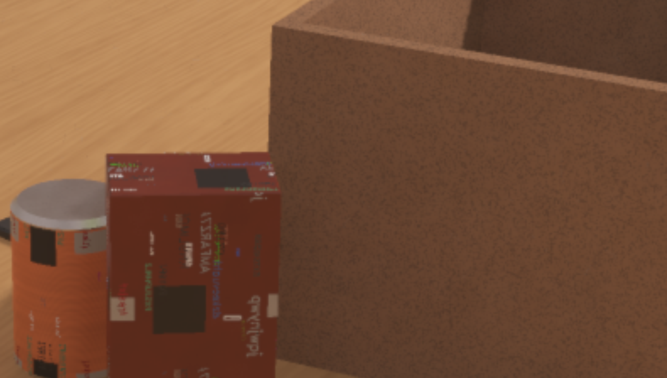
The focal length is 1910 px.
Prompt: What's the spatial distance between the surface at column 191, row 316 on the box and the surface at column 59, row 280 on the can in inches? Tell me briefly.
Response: 5.5 inches or so.

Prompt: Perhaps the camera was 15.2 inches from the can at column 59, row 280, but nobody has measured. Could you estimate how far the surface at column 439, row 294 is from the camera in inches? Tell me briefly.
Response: Maybe 45.6 inches.

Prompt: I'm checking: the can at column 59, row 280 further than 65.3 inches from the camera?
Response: no

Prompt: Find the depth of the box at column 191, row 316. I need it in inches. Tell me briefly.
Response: It's about 40.8 inches away.

